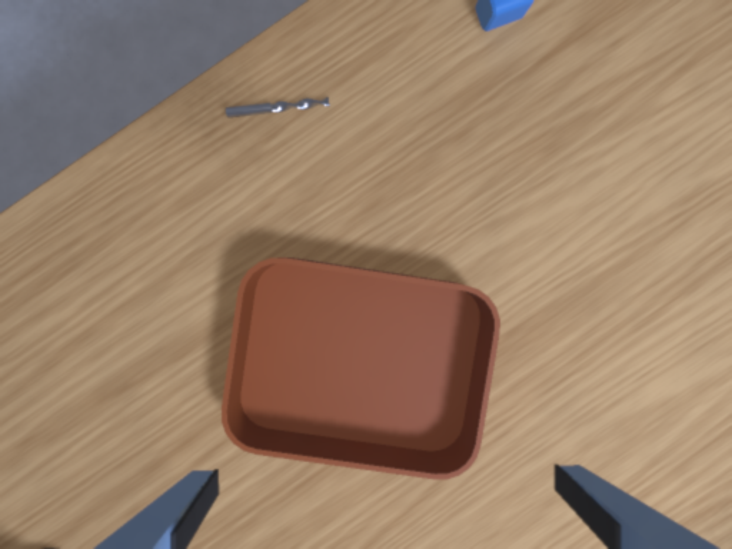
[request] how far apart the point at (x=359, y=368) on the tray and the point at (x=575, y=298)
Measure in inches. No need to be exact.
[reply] About 8 inches
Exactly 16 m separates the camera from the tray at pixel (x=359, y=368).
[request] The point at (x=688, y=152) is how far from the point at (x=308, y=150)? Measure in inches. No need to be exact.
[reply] About 14 inches
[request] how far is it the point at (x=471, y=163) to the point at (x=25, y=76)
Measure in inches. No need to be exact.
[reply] About 51 inches
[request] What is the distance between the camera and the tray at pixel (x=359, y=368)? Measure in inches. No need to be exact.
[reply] About 16 inches, going by the photo. Is 16 m a typo?
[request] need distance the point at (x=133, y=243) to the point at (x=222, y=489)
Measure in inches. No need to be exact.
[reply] About 10 inches
